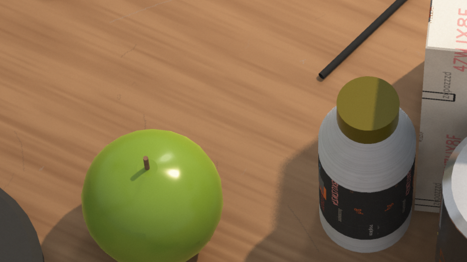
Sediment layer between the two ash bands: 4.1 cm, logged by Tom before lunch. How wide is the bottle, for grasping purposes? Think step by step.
Distance from the camera ≈ 100.6 cm
Edge pixels: (318, 164), (414, 164)
Size in pixels = 414 - 318 = 96 px
Focal length ≈ 2050 px
Physical size = distance from the camera × size in pixels / focal length = 100.6 × 96 / 2050 = 4.7 cm
